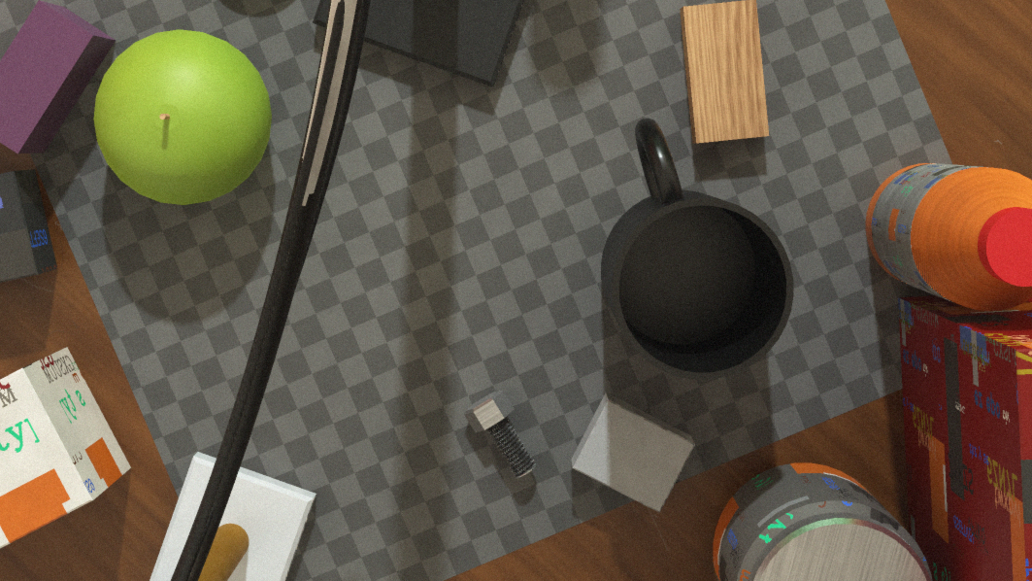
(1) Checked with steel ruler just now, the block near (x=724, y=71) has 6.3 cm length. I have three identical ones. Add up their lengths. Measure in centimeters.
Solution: 18.9 centimetres
